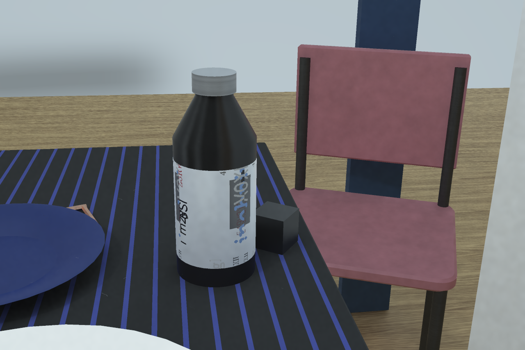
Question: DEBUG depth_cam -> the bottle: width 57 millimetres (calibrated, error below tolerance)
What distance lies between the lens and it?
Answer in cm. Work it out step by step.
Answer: Physical size ≈ 5.7 cm (as stated)
Edge pixels: (173, 177), (256, 177)
Apparent size = 256 − 173 = 83 px
Focal length ≈ 620 px
Depth = focal length × physical size ÷ apparent size = 620 × 5.7 ÷ 83 = 42.6 cm
